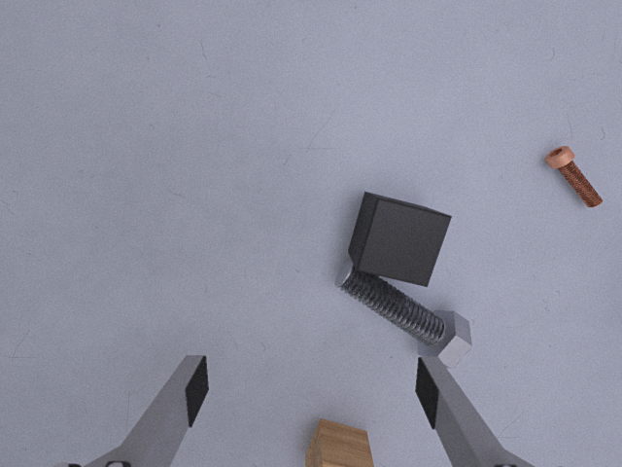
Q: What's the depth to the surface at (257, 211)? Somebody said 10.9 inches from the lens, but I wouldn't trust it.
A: The camera is 7.6 inches from the surface at (257, 211).
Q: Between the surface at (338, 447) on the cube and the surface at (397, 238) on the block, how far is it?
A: Looks like 5.9 inches.
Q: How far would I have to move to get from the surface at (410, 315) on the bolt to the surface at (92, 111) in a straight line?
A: 8.7 inches or so.
